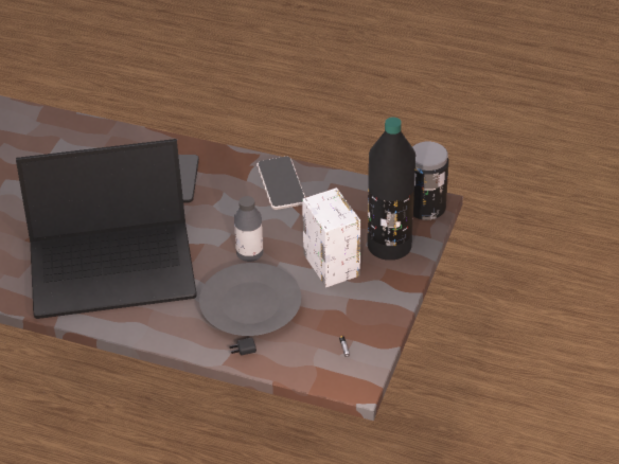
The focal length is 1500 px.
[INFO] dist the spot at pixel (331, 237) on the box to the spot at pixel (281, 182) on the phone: 33 cm
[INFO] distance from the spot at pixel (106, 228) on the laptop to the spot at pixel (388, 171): 60 cm
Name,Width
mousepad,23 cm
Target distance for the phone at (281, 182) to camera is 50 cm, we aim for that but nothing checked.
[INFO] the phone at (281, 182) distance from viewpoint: 310 cm
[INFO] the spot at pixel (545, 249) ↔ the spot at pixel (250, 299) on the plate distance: 155 cm
